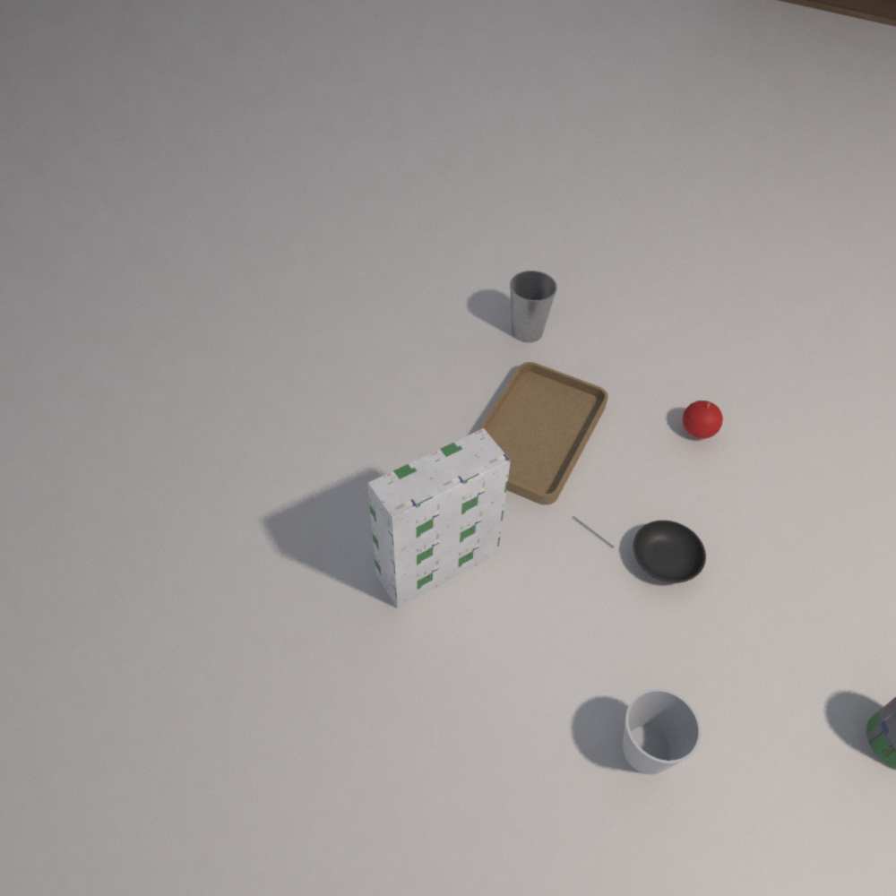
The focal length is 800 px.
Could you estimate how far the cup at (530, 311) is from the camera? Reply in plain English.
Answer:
133 cm.
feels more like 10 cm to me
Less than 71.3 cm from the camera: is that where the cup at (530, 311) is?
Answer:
no
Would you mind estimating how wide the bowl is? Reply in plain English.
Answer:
Probably around 9.6 cm.
